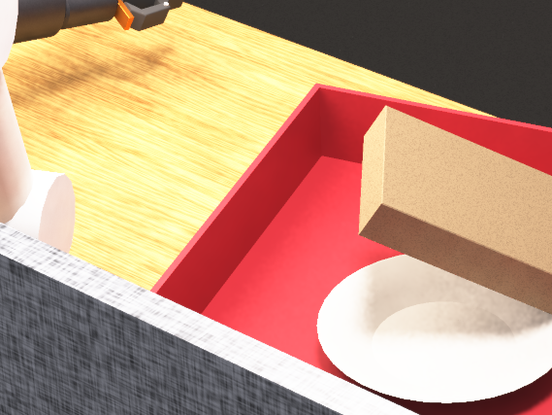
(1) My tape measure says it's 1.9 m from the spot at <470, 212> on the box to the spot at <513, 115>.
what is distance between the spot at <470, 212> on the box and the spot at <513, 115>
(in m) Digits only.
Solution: 1.9
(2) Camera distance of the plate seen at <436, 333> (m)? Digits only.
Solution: 2.27
